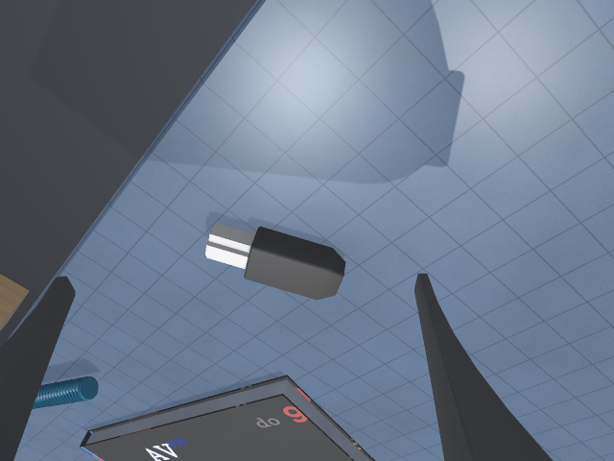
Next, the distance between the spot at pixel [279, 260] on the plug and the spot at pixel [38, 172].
140 cm
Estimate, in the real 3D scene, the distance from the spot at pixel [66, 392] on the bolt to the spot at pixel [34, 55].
113 cm
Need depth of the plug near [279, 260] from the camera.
16 cm
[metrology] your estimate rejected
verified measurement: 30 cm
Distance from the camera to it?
30 cm
